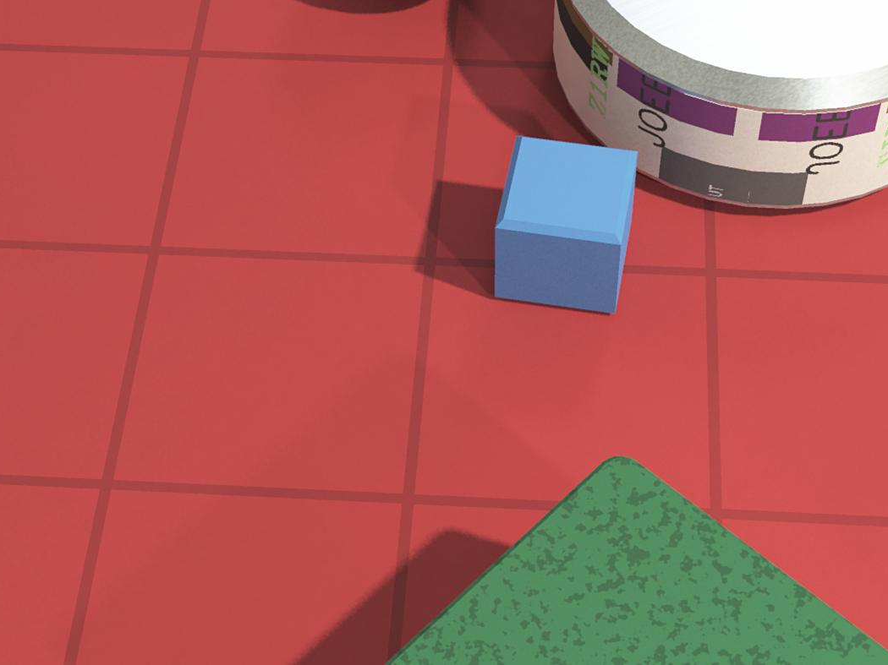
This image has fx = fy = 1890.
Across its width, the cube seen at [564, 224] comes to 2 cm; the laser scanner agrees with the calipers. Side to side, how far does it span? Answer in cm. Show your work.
Physical size: about 2.0 cm (as stated)
So the width is 2.0 cm.
